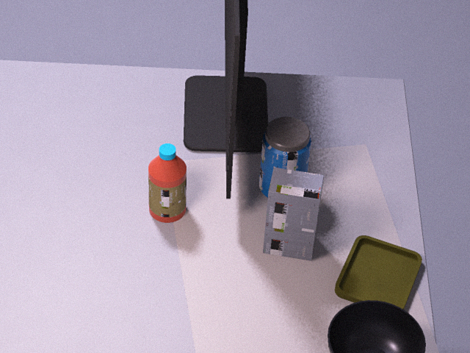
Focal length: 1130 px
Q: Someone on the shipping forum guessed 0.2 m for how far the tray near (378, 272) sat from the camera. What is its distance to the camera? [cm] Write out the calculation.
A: Real size ≈ 12.5 cm
Edges: (344, 263), (412, 286)
Size in the image = √((412 − 344)² + (286 − 263)²) = 72 px
Depth = focal length × real size / size in the image = 1130 × 12.5 / 72 = 196.2 cm
